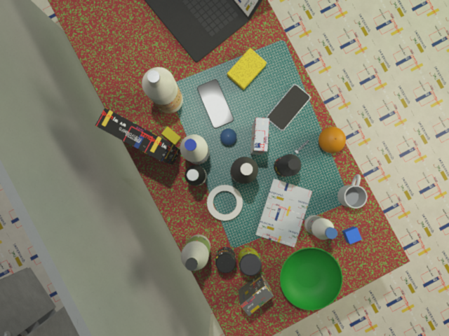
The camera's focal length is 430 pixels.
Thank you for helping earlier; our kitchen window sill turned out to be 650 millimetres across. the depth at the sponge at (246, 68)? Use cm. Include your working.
Actual size ≈ 11.3 cm
Edges: (234, 82), (258, 55)
Size in the image = √((258 - 234)² + (82 - 55)²) = 36 px
Depth = focal length · actual size / size in the image = 430 · 11.3 / 36 = 135.0 cm
